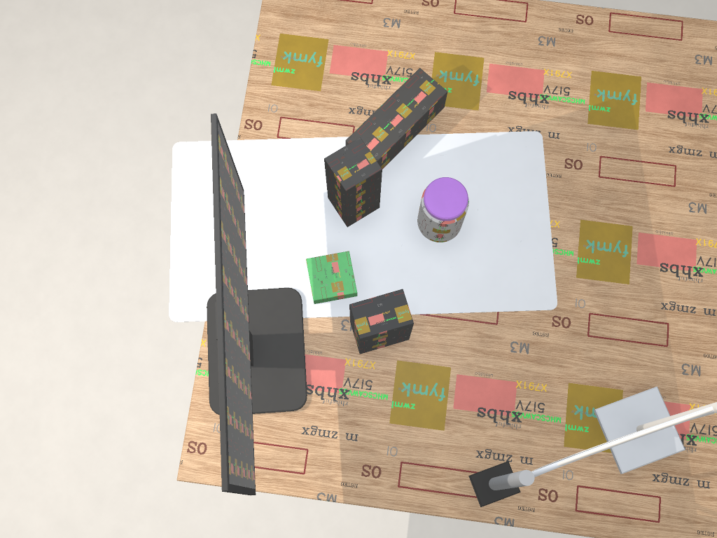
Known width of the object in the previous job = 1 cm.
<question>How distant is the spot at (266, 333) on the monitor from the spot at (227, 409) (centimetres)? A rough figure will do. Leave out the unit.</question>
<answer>46</answer>
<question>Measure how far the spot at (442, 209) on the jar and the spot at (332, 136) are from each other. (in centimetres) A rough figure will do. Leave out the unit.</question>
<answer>30</answer>
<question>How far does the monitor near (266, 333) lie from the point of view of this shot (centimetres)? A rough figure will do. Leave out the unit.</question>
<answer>162</answer>
